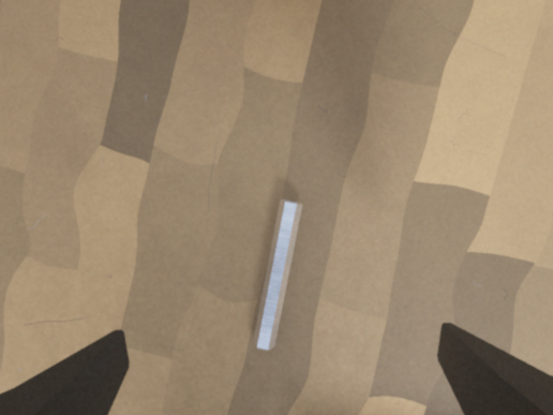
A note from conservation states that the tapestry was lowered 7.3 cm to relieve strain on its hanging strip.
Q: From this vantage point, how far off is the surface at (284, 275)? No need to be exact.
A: 14 cm.
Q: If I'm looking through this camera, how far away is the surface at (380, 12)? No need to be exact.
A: 14 cm.
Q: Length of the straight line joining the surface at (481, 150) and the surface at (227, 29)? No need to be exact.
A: 12 cm.
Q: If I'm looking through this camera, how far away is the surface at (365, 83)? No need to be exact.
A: 15 cm.
